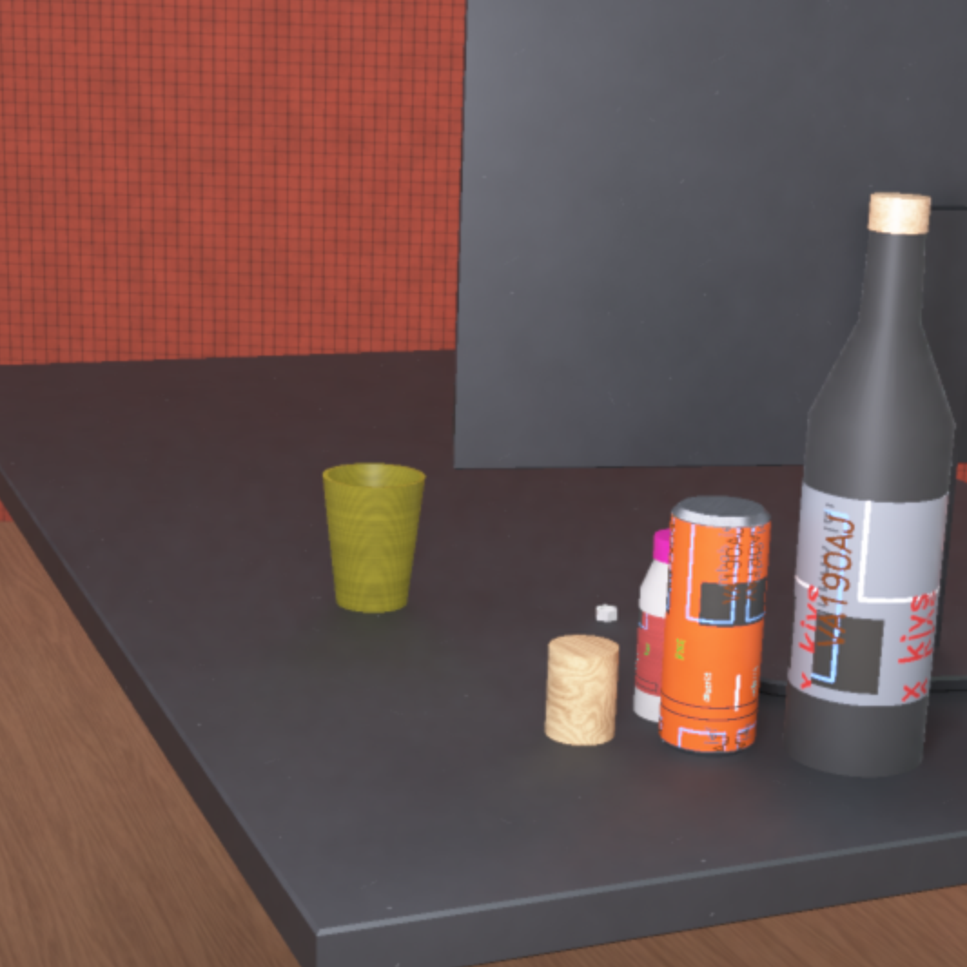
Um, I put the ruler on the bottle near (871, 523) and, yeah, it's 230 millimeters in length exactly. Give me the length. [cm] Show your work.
Real size = 23.0 cm (your figure)
Answer: 23.0 cm
